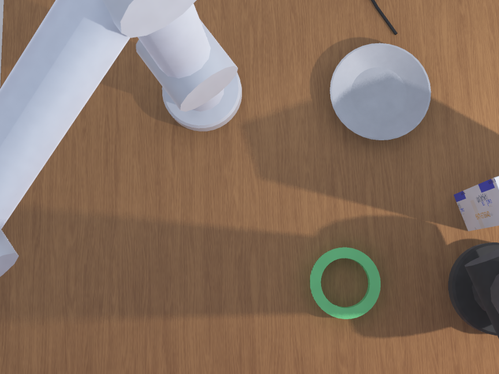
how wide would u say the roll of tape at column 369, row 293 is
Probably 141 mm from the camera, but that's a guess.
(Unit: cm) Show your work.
Distance ≈ 106.9 cm
Opposite edges: (309, 283), (380, 283)
Size in the image = 380 - 309 = 71 px
Focal length ≈ 690 px
Physical size = distance × size in the image / focal length = 106.9 × 71 / 690 = 11.0 cm
